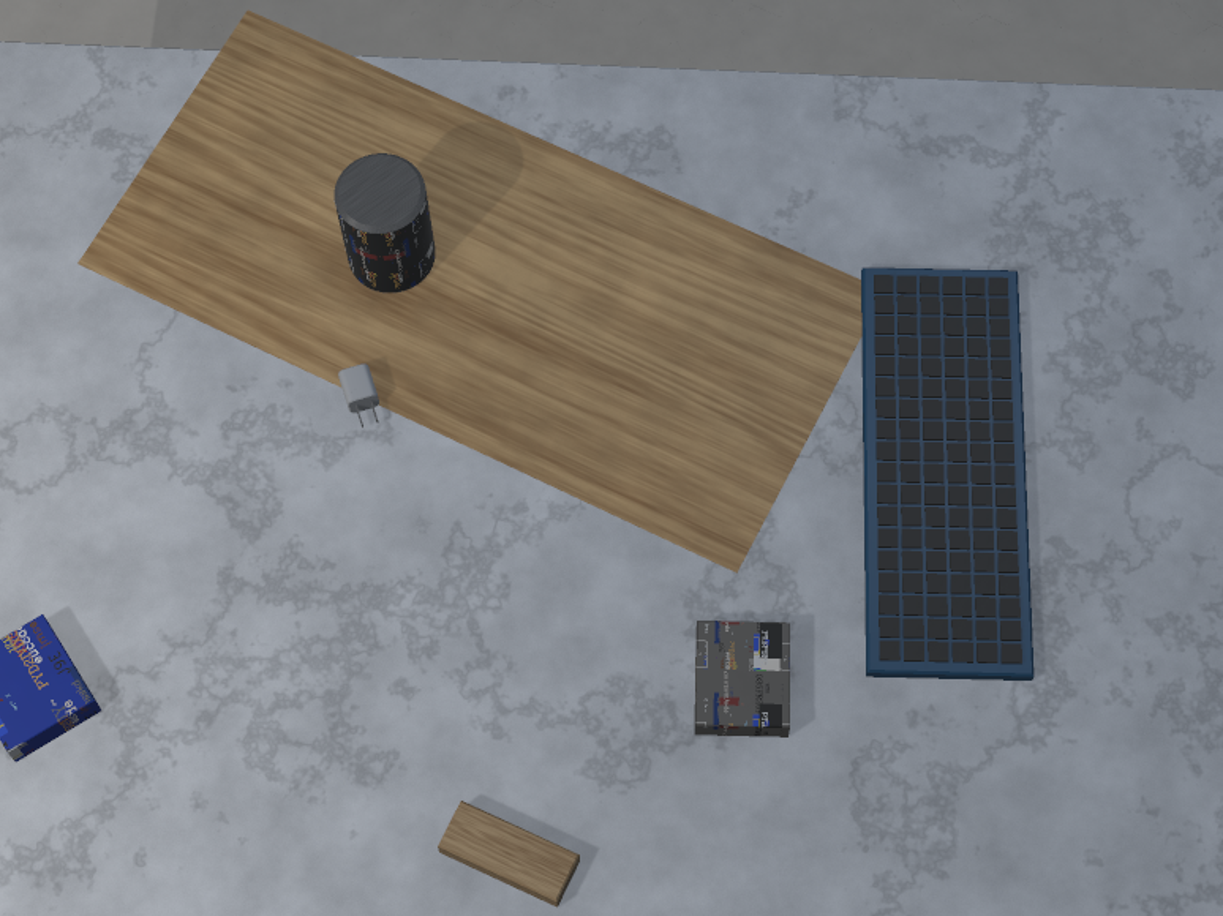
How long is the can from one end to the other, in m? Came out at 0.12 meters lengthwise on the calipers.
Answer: 0.12 meters
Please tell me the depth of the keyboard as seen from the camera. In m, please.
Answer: 1.93 meters
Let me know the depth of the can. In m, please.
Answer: 1.91 meters
